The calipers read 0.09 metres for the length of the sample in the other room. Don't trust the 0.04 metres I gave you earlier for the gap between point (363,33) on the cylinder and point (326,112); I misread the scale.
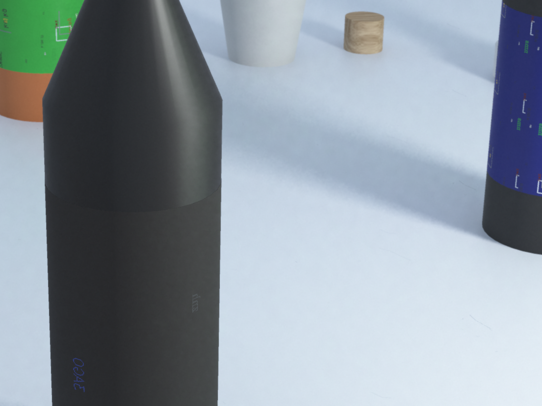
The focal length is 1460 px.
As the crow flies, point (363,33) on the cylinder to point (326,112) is 0.18 metres.
